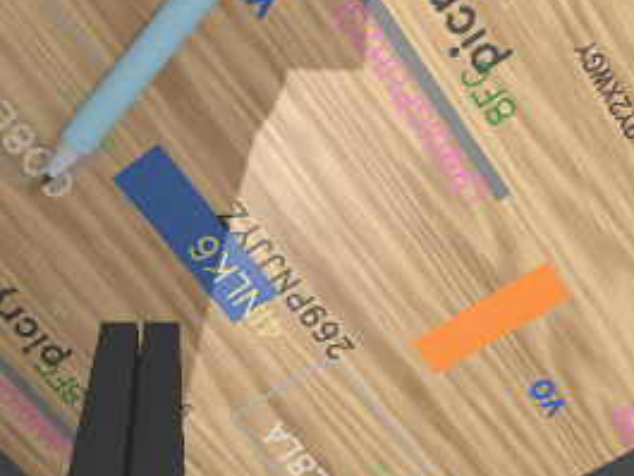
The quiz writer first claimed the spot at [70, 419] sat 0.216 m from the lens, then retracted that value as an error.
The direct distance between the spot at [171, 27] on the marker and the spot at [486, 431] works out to 0.189 m.
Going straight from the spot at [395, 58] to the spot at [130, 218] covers 0.101 m.
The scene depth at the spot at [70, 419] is 0.262 m.
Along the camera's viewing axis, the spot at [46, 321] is 0.245 m out.
